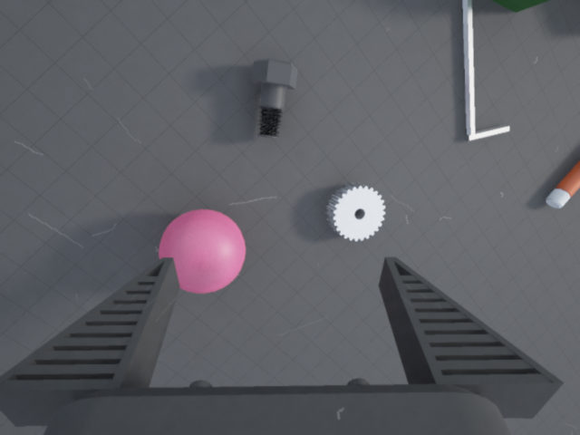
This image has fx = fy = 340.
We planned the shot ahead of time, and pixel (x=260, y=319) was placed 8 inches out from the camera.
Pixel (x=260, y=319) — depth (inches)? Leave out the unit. 8
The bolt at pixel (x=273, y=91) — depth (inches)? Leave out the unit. 6.2
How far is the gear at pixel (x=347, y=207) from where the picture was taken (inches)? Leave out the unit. 7.3
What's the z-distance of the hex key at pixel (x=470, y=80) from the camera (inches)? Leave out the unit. 7.6
